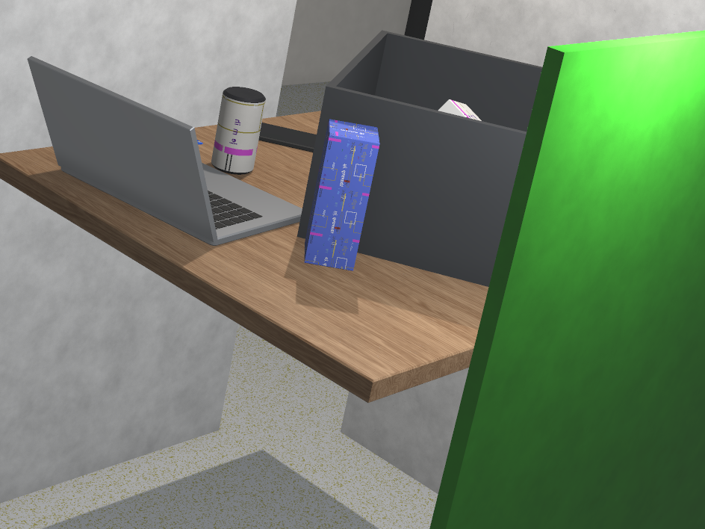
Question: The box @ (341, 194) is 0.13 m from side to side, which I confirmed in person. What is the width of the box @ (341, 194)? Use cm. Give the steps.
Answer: Actual size ≈ 13.0 cm (your figure)
Answer: 13.0 cm
